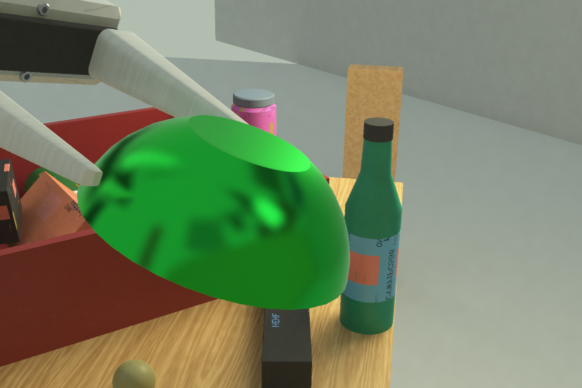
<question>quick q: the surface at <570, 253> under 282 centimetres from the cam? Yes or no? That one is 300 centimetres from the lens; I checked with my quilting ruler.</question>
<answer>No</answer>
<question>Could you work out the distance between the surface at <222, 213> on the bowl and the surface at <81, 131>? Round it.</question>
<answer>~112 centimetres</answer>
